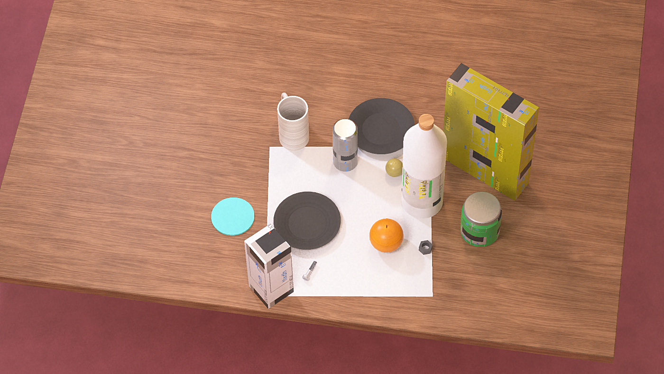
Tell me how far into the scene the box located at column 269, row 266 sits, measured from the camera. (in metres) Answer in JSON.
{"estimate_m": 3.86}
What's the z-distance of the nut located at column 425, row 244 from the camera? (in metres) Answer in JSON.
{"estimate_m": 4.06}
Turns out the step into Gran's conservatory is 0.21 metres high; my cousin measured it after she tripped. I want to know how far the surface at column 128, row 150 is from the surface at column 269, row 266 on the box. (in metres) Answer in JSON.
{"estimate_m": 0.53}
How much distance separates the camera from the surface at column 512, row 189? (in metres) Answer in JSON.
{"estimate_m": 4.1}
